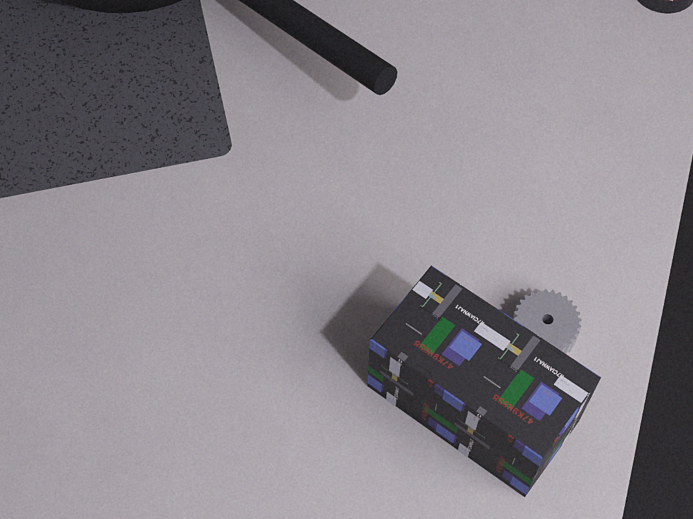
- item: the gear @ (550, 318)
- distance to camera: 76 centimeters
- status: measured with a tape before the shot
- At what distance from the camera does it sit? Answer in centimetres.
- You said it's 76 centimeters.
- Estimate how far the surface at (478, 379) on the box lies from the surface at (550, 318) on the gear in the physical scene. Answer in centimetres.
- Straight line: 9.9 centimeters.
